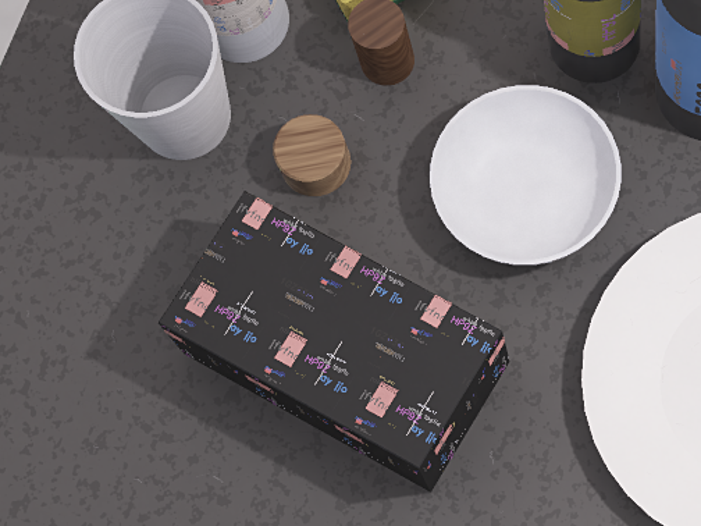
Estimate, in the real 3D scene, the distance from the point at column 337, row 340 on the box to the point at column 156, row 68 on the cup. About 24 centimeters apart.
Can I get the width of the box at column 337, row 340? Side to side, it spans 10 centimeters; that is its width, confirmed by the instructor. The answer is 10 centimeters.
